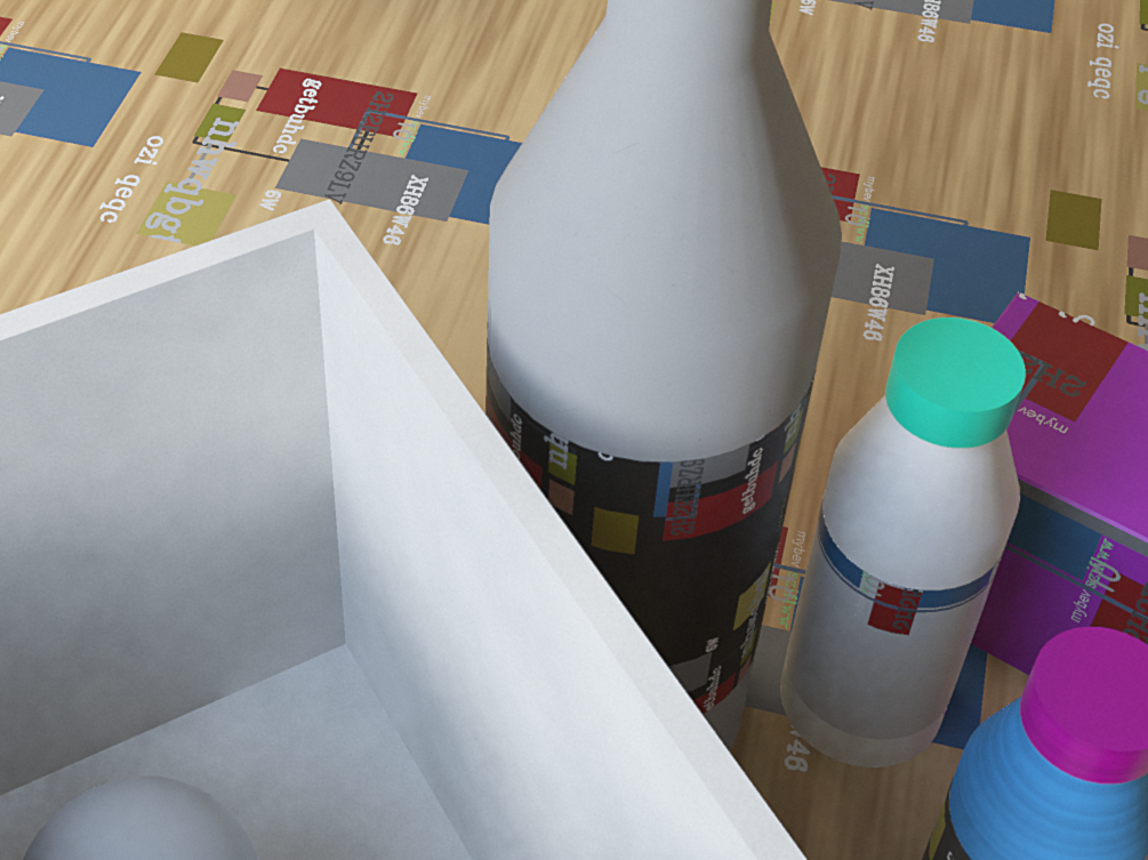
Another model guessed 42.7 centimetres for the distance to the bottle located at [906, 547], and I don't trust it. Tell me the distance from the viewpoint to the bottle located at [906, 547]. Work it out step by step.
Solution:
Actual size ≈ 4.5 cm
Endpoints: (818, 519), (998, 564)
Size in the image = sqrt((998 - 818)^2 + (564 - 519)^2) = 186 px
Focal length ≈ 1840 px
Distance from the camera = focal length * actual size / size in the image = 1840 * 4.5 / 186 = 44.5 cm
